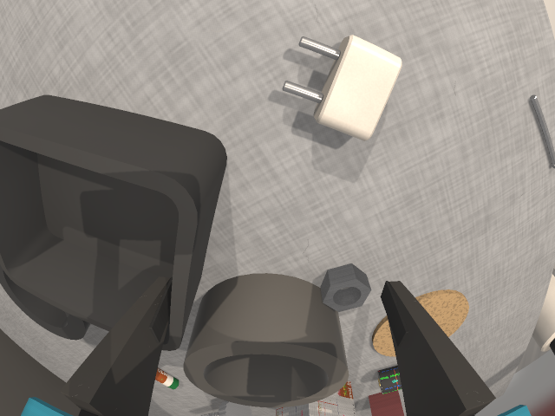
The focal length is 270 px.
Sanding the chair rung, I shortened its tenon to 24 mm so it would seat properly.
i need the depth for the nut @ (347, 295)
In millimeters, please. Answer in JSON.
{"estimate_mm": 161}
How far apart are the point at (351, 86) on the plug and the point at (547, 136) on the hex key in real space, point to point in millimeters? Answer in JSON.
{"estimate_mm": 138}
